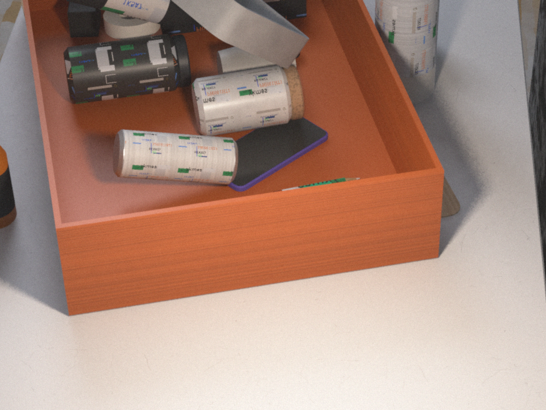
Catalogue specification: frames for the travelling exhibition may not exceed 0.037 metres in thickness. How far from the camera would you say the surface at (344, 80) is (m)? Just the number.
1.85
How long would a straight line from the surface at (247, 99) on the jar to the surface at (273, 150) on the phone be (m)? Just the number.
0.07
